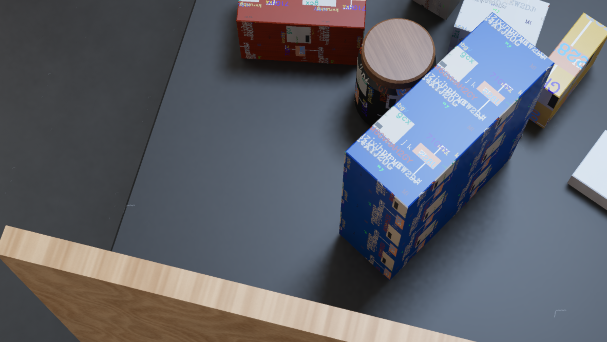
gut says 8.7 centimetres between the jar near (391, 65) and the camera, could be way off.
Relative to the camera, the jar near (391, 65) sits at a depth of 88.1 centimetres.
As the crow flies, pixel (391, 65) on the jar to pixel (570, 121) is 20.1 centimetres.
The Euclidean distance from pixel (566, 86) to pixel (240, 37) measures 29.3 centimetres.
